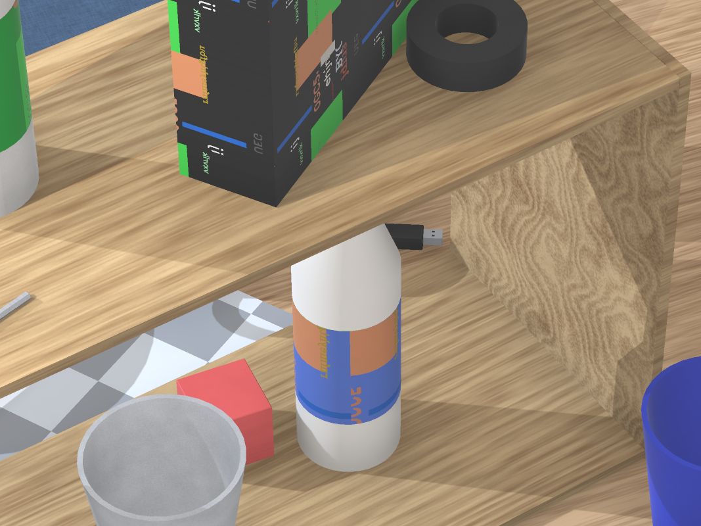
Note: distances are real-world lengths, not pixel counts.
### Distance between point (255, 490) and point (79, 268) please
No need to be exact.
1 foot.

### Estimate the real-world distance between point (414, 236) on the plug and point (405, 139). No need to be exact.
1 foot.

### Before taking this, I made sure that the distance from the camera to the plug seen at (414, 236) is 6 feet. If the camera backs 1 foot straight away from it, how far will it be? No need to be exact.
7 feet.

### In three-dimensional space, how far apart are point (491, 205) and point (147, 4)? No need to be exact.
5 feet.

